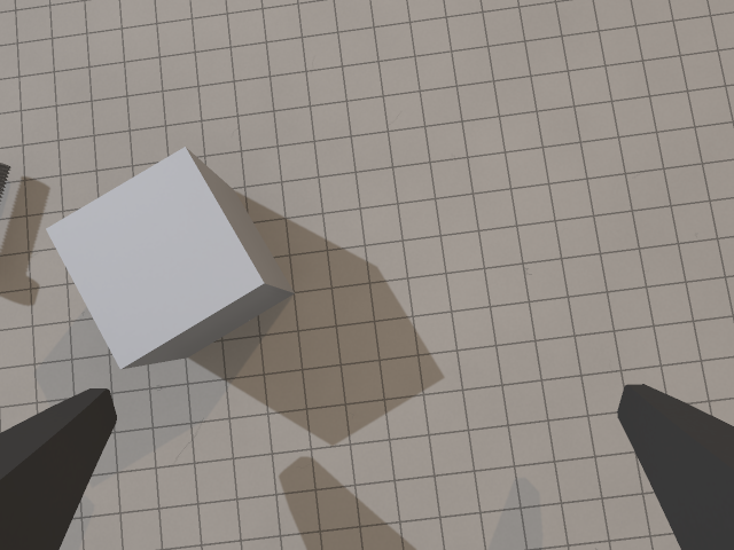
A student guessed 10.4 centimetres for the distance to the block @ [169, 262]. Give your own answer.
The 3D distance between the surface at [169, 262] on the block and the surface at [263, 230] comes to 3.7 centimetres.
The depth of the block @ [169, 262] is 9.7 centimetres.
